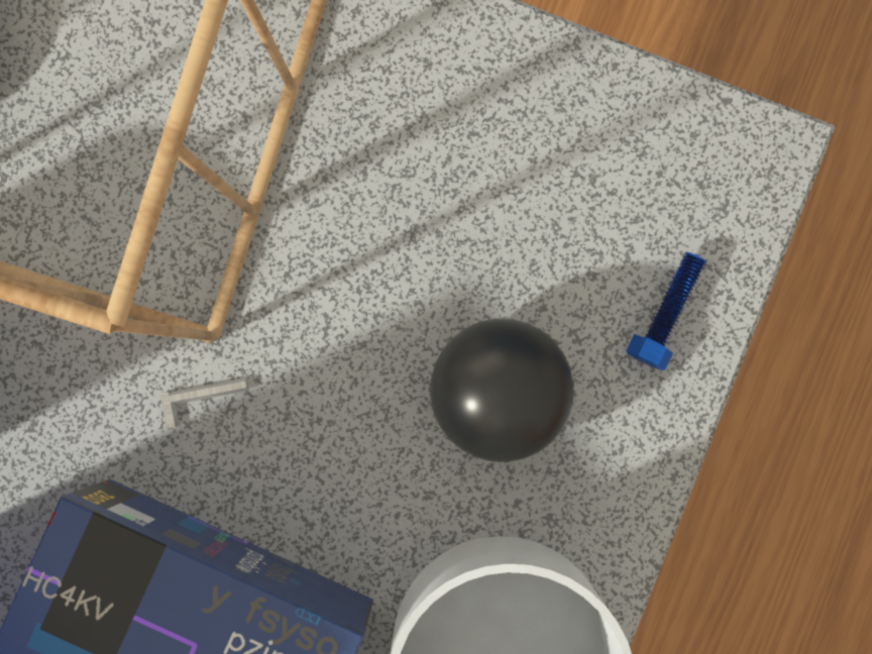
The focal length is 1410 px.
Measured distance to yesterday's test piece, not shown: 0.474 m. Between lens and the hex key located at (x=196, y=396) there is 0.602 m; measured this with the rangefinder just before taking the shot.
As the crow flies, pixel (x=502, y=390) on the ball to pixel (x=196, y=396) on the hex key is 0.139 m.
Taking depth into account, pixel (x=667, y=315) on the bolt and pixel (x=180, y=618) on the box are 0.235 m apart.
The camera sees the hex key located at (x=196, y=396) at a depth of 0.602 m.
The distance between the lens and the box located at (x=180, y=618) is 0.525 m.
